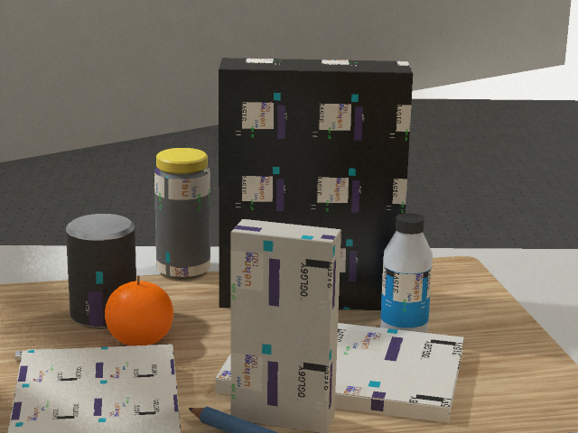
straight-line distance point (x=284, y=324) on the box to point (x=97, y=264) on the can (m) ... 0.28
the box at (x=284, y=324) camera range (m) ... 1.04
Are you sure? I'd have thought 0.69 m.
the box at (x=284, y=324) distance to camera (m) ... 1.04
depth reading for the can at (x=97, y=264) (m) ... 1.24
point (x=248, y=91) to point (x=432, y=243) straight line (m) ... 2.72
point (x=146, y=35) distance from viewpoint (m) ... 4.9
